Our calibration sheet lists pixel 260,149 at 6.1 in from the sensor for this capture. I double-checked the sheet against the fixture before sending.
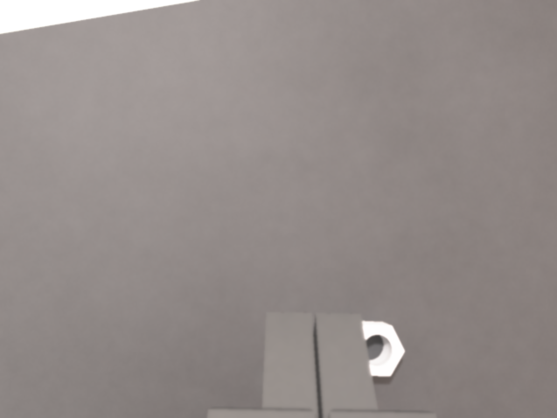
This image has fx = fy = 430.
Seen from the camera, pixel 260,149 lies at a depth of 6.1 in.
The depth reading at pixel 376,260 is 6.1 in.
